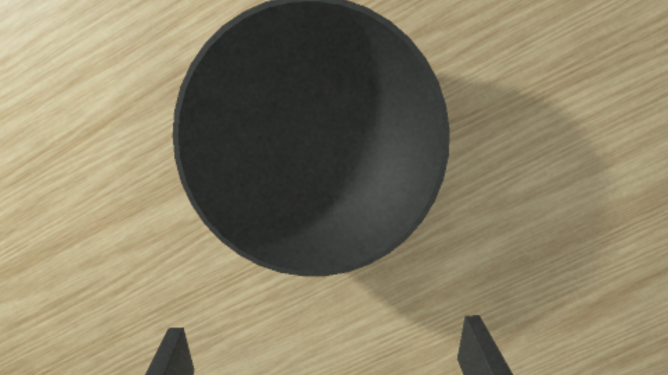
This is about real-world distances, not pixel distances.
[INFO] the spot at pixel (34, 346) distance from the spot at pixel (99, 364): 4.9 cm
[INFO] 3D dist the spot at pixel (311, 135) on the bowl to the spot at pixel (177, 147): 8 cm
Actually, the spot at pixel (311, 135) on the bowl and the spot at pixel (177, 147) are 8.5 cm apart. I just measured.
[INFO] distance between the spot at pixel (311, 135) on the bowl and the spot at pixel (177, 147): 8.5 cm
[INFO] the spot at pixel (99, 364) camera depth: 30.6 cm
